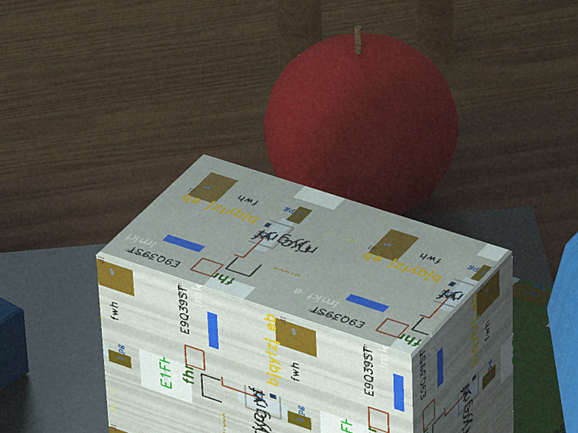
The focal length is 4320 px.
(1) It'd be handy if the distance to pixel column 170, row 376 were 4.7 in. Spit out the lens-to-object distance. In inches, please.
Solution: 48.1
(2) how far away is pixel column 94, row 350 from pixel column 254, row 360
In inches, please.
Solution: 10.1
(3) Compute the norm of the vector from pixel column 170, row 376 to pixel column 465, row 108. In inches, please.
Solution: 73.5
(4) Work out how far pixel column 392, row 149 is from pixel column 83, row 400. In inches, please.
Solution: 5.5
